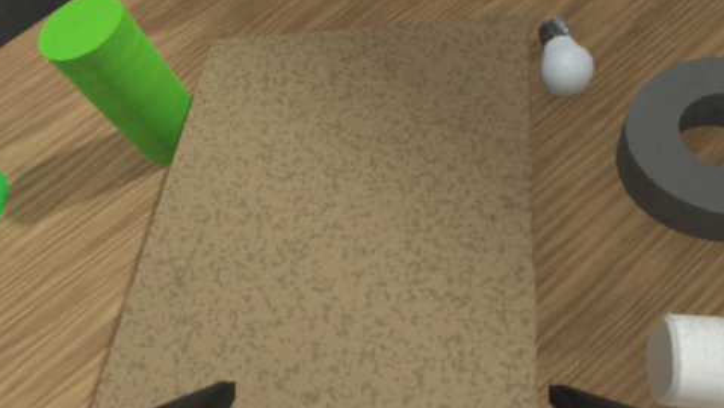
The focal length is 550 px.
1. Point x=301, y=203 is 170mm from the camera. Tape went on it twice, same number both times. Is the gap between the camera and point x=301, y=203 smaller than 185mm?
yep
